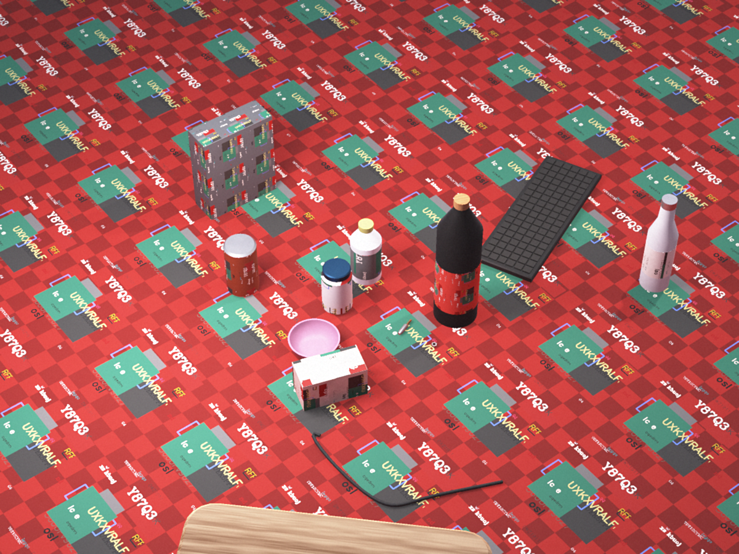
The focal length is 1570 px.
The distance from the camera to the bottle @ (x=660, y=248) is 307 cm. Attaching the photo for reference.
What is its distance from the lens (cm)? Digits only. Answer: 307
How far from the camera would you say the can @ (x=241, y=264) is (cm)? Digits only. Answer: 308
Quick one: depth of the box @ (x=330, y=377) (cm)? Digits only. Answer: 291
